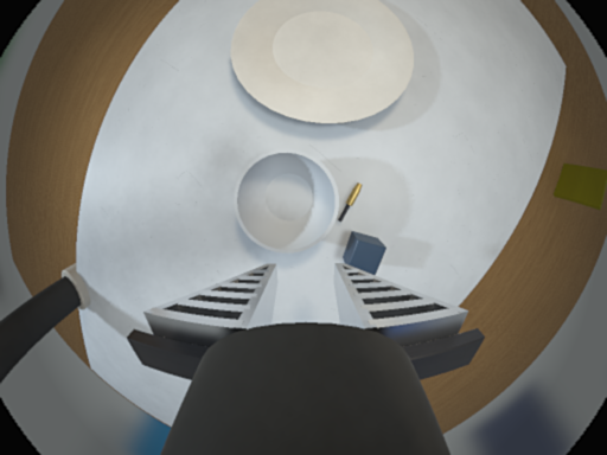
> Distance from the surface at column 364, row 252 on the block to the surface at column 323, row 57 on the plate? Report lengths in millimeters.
I get 184mm.
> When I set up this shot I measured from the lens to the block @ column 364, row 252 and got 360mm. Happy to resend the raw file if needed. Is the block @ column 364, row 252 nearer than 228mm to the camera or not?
No.
